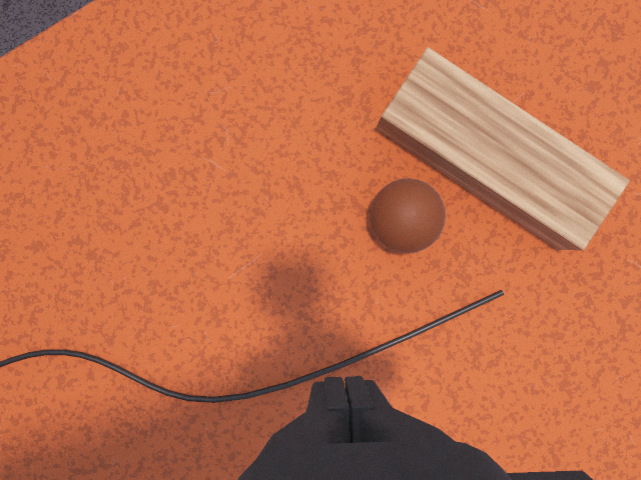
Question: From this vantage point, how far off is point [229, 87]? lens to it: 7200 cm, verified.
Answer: That 7200 cm doesn't fit this picture. I'd estimate 31 cm.

